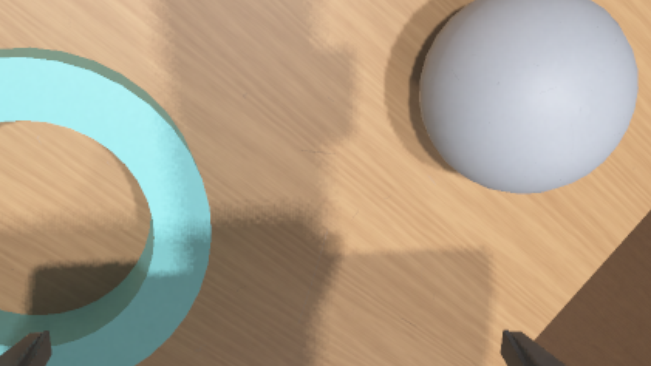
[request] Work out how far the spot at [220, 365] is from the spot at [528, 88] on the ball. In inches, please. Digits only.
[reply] 6
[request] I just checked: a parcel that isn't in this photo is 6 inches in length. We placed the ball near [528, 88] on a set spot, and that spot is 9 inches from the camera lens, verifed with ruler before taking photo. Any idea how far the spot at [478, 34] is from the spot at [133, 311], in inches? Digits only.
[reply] 6
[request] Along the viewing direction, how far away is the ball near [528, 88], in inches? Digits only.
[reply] 9
